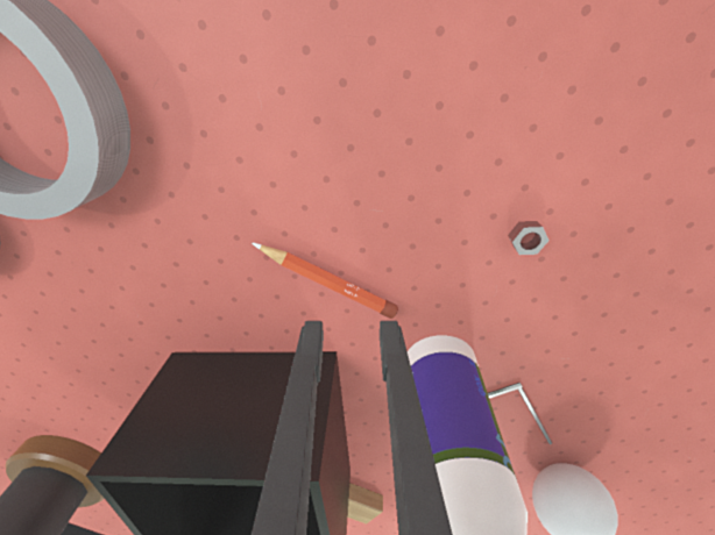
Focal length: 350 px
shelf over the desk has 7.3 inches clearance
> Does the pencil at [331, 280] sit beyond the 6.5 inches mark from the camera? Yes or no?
Yes
